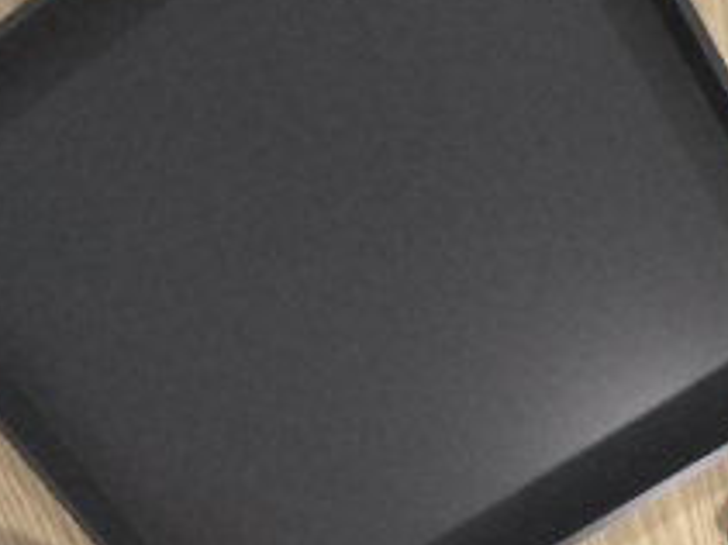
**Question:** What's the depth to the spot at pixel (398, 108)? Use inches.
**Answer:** Roughly 14.7 inches

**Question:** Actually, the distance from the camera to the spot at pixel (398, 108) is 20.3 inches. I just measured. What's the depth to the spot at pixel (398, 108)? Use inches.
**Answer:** 20.3 inches

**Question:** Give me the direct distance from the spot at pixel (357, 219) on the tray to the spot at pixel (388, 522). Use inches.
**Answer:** Roughly 7.2 inches

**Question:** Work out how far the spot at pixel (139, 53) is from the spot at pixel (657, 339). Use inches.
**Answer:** Roughly 12.7 inches

